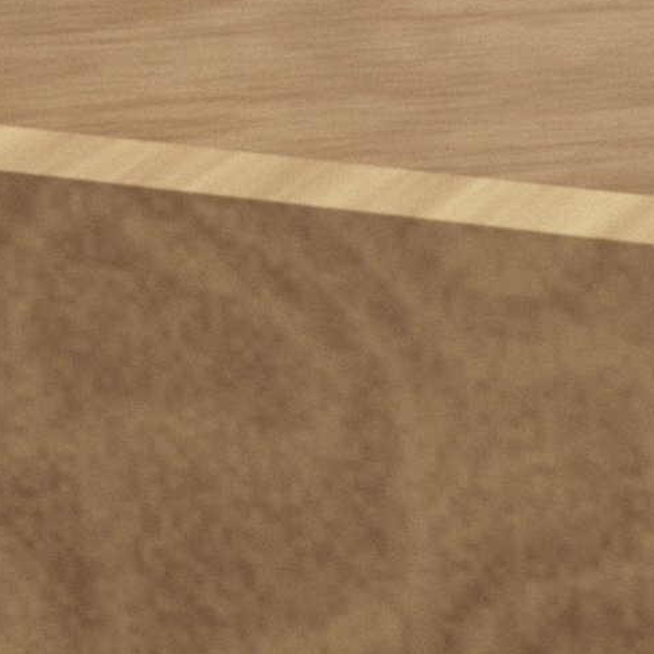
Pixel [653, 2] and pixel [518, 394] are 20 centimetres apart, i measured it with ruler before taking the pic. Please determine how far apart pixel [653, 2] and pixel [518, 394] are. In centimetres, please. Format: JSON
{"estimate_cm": 20}

